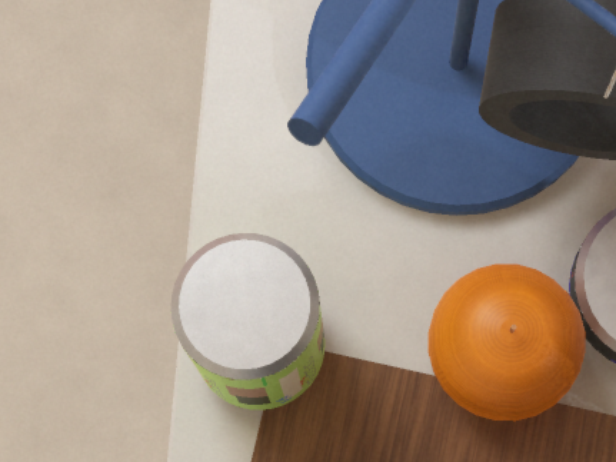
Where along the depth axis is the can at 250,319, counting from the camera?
31.8 in
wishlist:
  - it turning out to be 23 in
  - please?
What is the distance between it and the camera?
31.8 in
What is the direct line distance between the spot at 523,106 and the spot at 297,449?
8.1 in
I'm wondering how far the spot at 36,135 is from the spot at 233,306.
33.8 in
